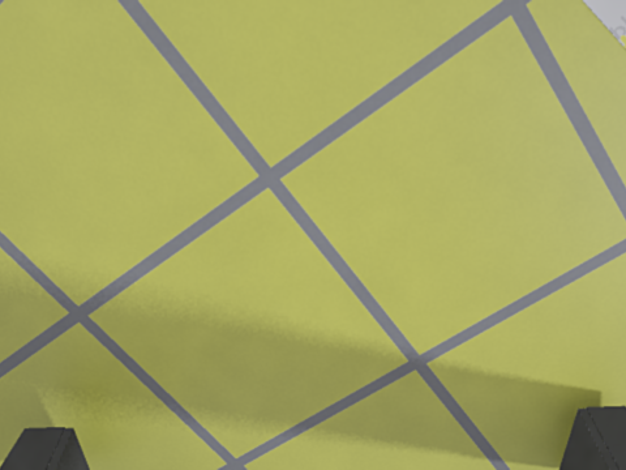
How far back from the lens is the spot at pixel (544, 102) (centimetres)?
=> 9.9 centimetres
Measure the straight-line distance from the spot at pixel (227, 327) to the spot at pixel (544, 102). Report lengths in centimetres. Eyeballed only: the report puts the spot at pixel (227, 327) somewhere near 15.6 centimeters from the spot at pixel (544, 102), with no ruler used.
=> 7.7 centimetres
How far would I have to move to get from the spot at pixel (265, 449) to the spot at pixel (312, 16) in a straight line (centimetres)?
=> 9.8 centimetres
